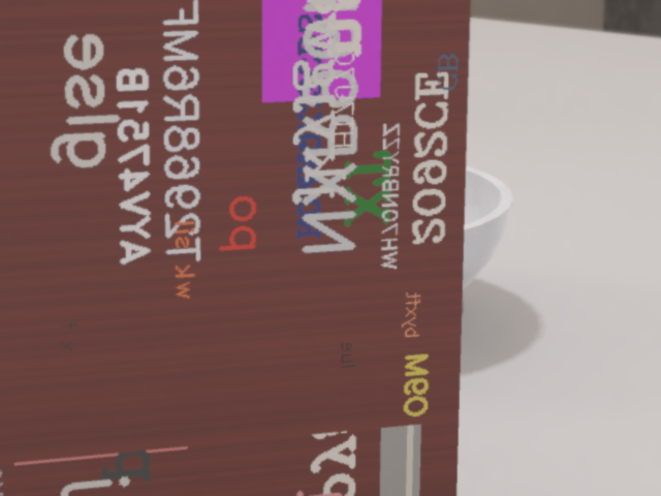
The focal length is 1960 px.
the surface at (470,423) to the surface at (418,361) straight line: 5 in
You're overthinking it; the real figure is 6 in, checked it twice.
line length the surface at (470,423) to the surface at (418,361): 6 in
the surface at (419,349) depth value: 19 in
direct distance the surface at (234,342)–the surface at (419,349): 2 in
